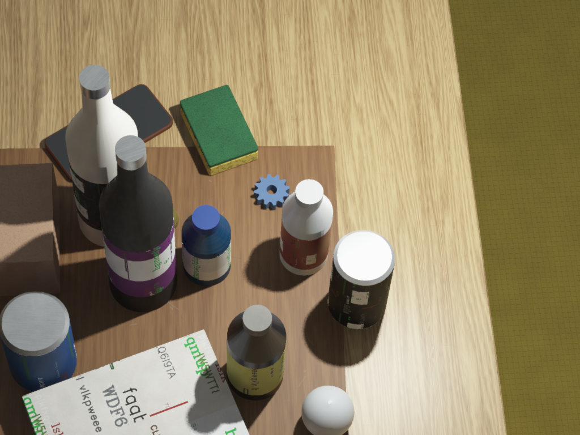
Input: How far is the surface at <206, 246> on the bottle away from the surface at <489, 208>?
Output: 1.08 m
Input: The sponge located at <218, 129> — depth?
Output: 2.01 m
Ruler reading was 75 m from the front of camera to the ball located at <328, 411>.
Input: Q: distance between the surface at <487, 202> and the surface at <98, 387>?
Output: 1.17 m
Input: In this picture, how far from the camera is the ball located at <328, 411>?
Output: I think there's been a mix-up: it looks like 1.82 m, not 75 m.
